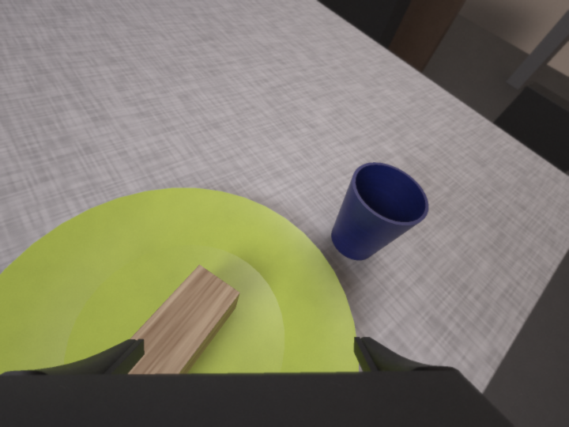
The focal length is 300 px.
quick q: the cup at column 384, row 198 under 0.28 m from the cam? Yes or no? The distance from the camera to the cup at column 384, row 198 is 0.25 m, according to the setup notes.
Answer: yes
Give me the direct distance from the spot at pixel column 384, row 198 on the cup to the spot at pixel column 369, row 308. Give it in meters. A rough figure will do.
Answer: 0.09 m
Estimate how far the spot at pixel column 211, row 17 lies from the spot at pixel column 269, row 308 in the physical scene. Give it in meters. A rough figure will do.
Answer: 0.46 m
